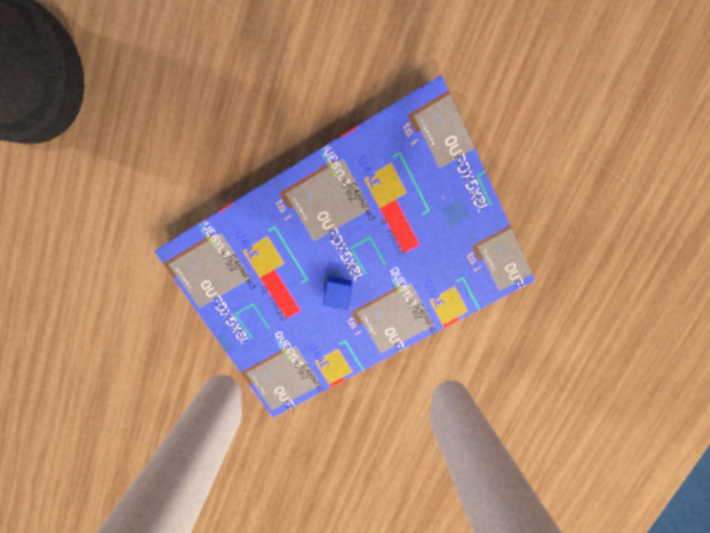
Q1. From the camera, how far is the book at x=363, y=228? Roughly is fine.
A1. 0.25 m.

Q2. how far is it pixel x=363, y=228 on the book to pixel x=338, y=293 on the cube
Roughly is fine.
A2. 0.05 m.

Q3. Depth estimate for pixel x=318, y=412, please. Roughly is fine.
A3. 0.3 m.

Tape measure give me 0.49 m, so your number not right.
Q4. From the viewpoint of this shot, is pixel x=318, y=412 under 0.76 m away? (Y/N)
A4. Y.

